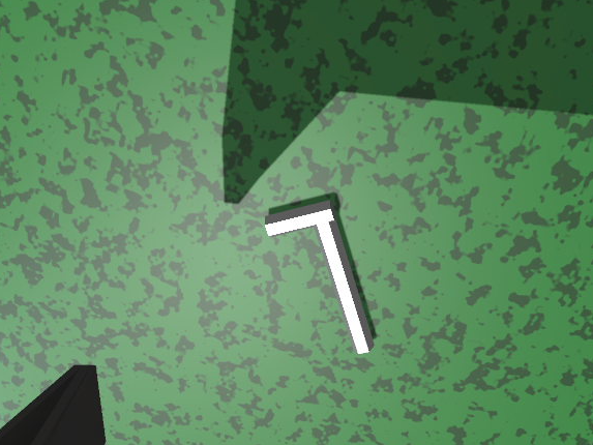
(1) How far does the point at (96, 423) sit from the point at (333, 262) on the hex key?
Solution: 71 millimeters.
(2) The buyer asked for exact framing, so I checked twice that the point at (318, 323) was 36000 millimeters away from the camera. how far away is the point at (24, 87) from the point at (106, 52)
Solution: 25 millimeters.
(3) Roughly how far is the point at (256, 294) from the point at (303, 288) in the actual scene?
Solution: 14 millimeters.
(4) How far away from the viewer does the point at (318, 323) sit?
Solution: 36000 millimeters can't be right. It looks like about 173 millimeters.
